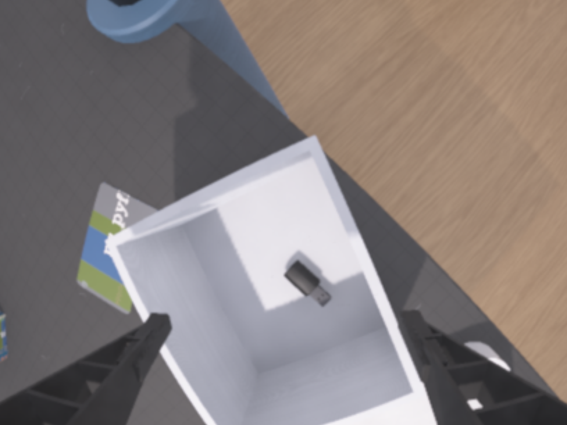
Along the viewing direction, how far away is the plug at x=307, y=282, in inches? 8
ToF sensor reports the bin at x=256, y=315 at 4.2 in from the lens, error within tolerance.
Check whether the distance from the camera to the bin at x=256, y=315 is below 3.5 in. No.
